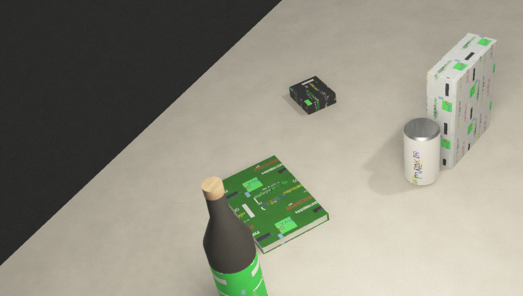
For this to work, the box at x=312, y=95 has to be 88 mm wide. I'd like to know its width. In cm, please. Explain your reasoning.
Distance ≈ 148.6 cm
Endpoints: (296, 102), (328, 87)
Span in pixels = √((328 - 296)² + (102 - 87)²) = 35 px
Focal length ≈ 640 px
True span = distance × span in pixels / focal length = 148.6 × 35 / 640 = 8.1 cm
